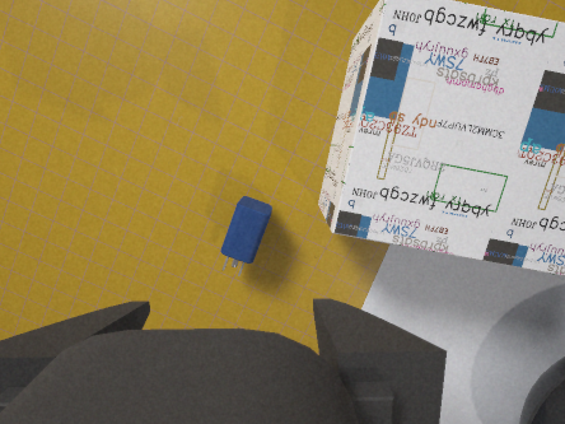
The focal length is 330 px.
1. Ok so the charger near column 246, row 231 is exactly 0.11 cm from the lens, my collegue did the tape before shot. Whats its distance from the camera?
I think there's been a mix-up: it looks like 23 cm, not 0.11 cm.
